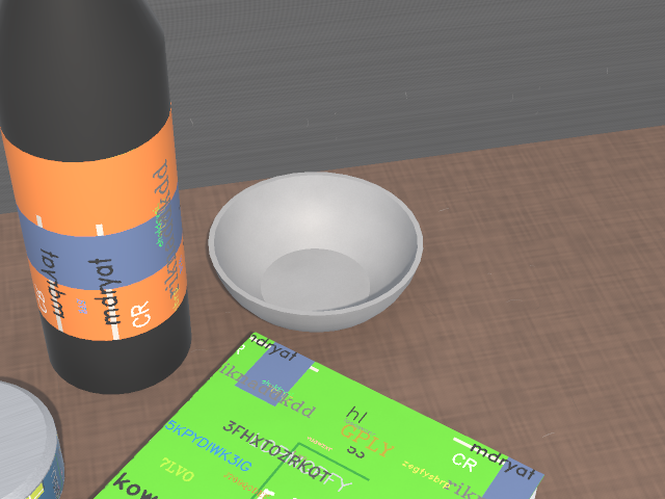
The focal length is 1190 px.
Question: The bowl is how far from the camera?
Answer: About 27 inches.

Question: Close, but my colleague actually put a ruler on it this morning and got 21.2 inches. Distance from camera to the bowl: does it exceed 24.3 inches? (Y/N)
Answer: N.

